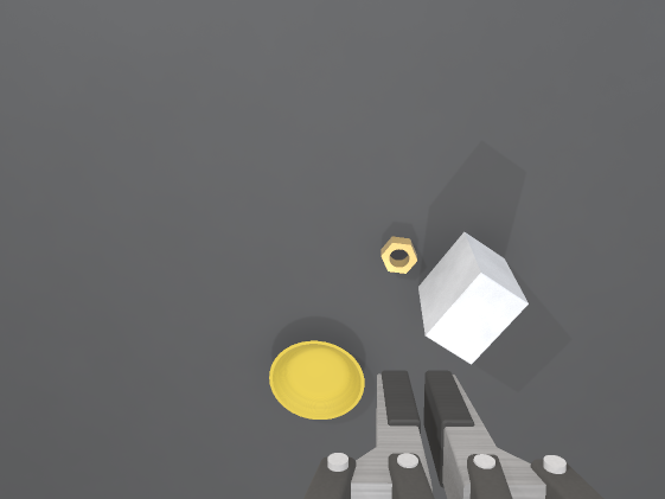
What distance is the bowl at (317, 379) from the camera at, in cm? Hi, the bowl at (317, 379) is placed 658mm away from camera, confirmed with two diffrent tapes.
65.8 cm from the camera.
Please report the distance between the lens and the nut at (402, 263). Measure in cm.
57.6 cm.
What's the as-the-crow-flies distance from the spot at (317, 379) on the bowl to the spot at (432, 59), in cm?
It comes to 40.8 cm.
